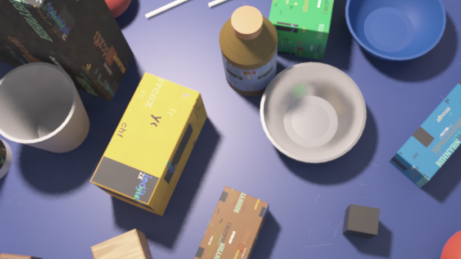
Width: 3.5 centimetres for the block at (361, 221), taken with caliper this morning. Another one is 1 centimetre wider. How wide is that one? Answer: That comes to 4.5 centimetres.
